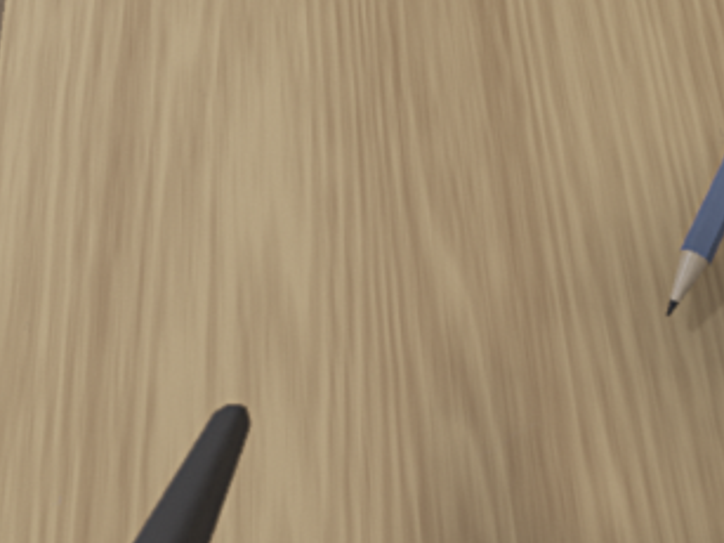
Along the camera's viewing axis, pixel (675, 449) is 7.6 inches out.
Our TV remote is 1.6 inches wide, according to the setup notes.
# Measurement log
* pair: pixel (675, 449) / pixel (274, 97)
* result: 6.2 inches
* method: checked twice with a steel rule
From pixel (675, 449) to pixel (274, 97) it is 6.2 inches.
